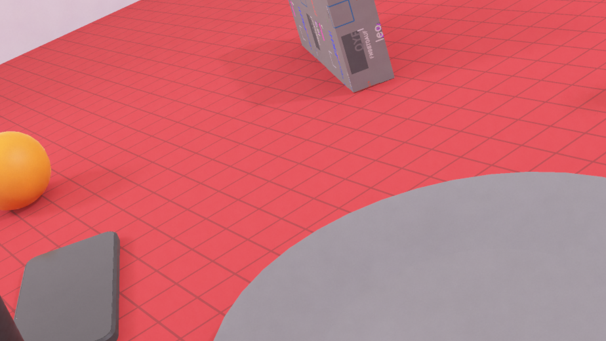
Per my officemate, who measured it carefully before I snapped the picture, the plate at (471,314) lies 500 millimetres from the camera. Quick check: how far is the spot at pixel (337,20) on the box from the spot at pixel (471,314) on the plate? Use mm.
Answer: 392 millimetres
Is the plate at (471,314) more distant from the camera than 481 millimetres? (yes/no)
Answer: Yes
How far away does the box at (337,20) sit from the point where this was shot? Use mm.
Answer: 823 millimetres
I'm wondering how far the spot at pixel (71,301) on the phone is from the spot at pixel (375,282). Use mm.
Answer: 224 millimetres
